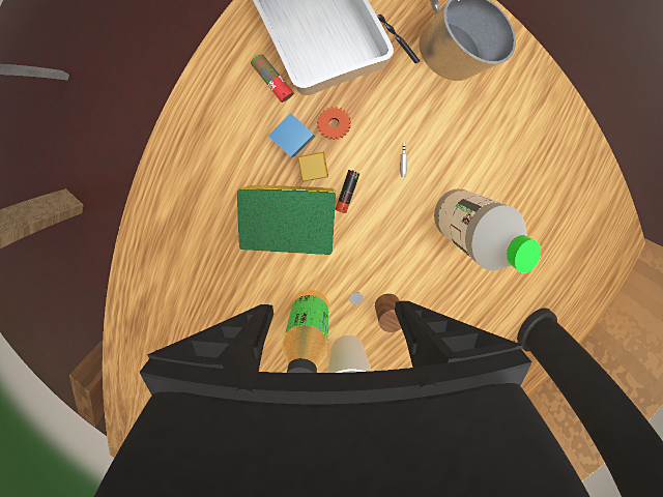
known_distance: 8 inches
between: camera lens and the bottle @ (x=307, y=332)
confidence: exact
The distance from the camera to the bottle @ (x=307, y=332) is 8 inches.
